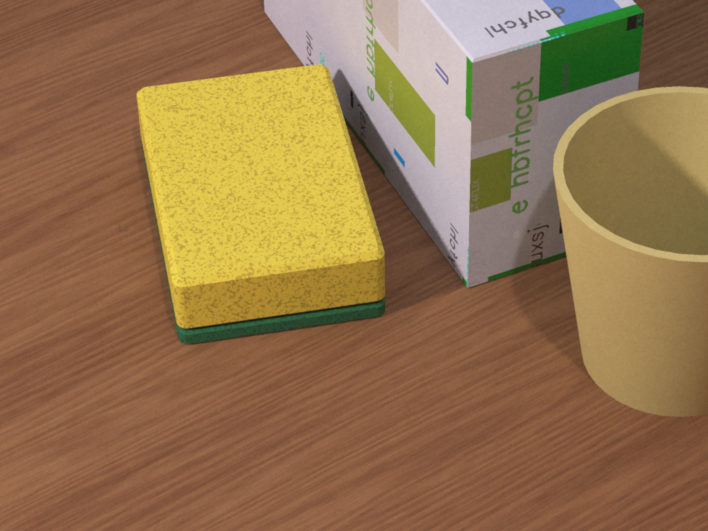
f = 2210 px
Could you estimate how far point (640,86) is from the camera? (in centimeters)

roughly 81.4 cm

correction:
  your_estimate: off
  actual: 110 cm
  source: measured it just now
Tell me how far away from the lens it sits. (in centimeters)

110 cm

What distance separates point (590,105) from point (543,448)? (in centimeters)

roughly 15 cm

